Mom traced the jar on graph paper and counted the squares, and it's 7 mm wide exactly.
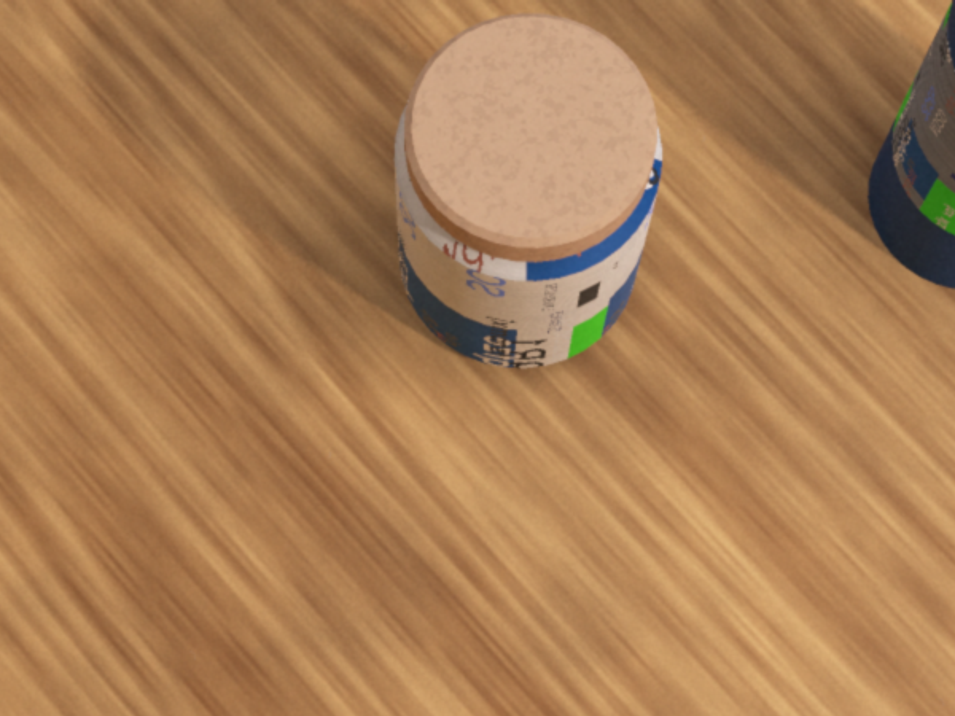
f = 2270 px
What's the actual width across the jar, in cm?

I think there's been a mix-up: it looks like 7cm, not 7 mm.

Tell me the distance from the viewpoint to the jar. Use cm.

It's roughly 59.2cm from the lens.

